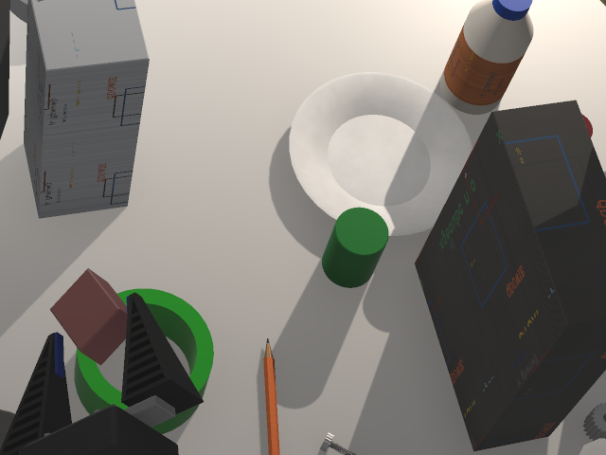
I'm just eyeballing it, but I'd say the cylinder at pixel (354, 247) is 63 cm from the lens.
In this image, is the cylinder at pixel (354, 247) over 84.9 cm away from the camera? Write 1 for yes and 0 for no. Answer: 1
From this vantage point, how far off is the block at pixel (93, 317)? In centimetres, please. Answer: 91.1 cm
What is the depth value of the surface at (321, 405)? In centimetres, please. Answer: 124.5 cm
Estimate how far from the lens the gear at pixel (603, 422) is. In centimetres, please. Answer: 125.4 cm
